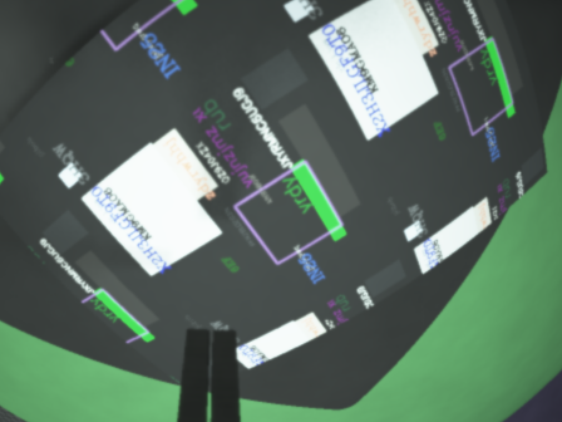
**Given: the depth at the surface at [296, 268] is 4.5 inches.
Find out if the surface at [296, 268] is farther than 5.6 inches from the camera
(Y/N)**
N

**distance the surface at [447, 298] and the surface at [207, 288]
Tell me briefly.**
5.9 inches

